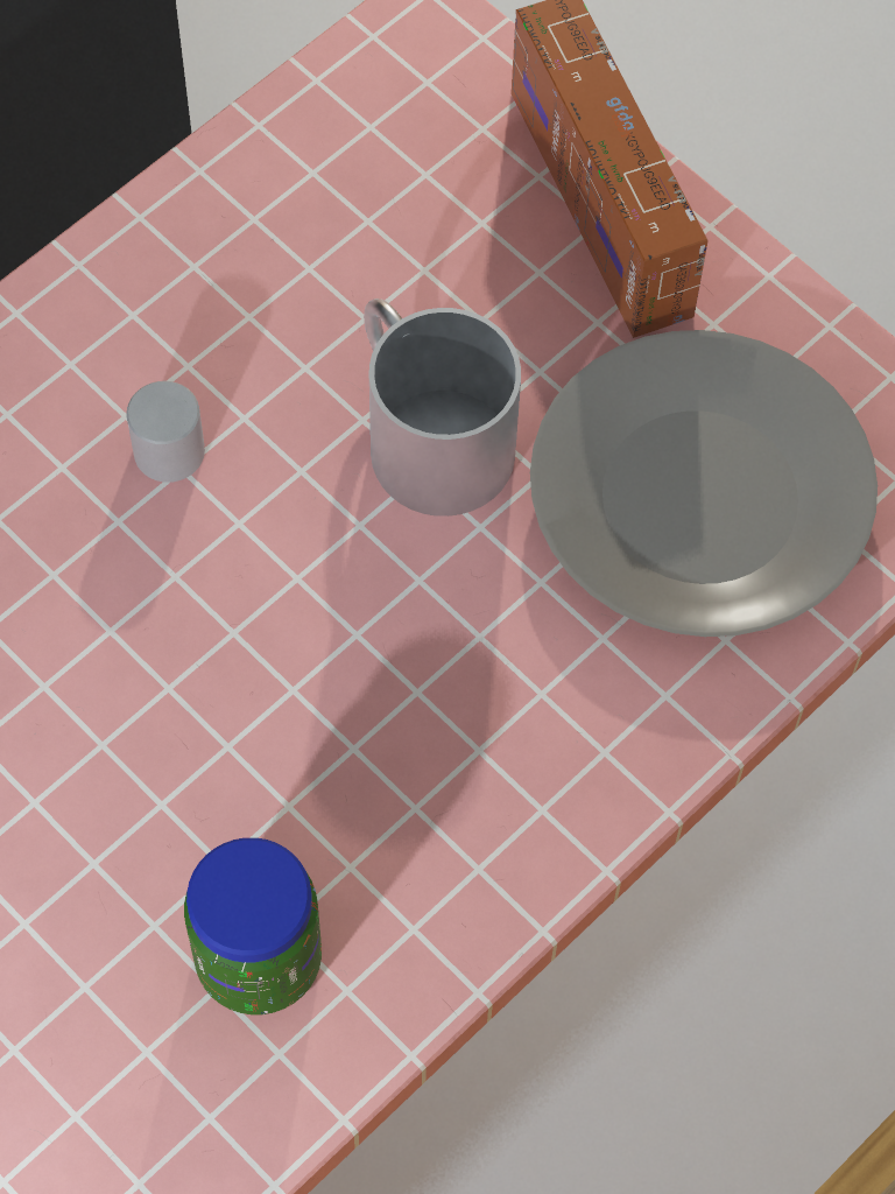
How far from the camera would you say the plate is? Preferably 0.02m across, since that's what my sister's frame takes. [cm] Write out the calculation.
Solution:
True span ≈ 19.8 cm
Opposite edges: (530, 483), (876, 483)
Span in the image = 876 - 530 = 346 px
Focal length ≈ 2690 px
Distance = focal length * true span / span in the image = 2690 * 19.8 / 346 = 153.9 cm
